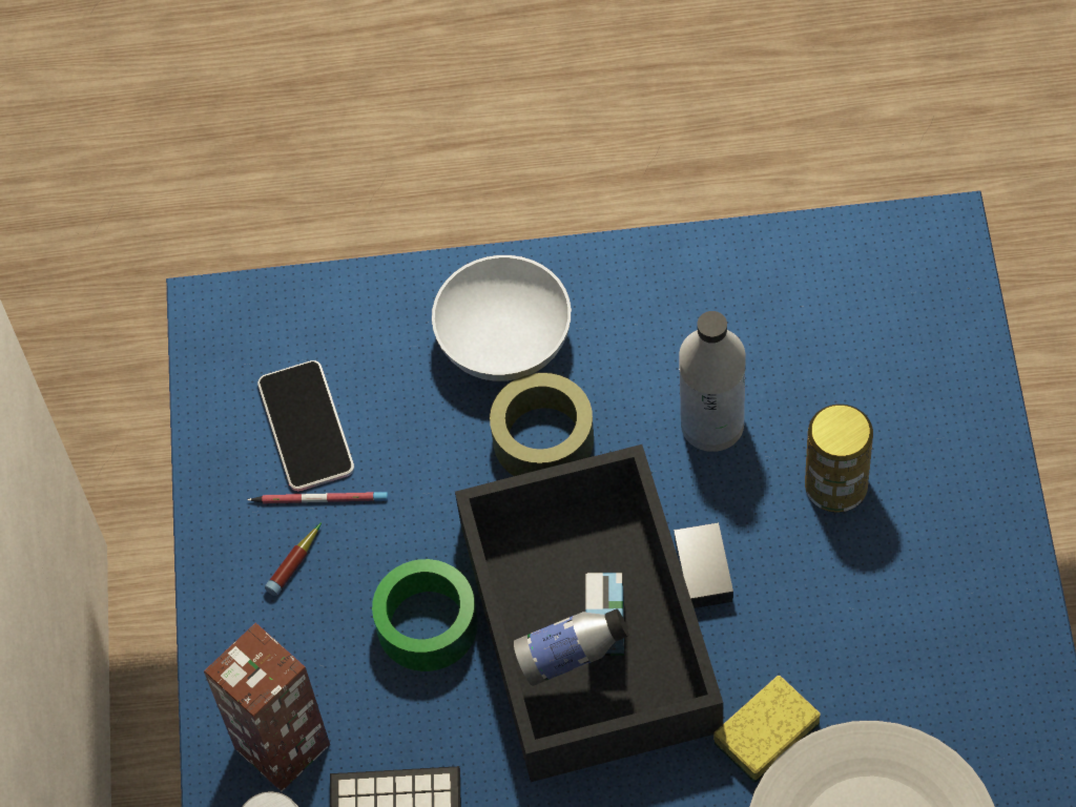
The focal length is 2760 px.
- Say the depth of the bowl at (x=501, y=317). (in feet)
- 9.9 feet
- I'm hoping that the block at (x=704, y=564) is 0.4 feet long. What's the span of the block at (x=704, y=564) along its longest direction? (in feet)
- 0.3 feet
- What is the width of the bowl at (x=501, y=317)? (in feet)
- 0.5 feet
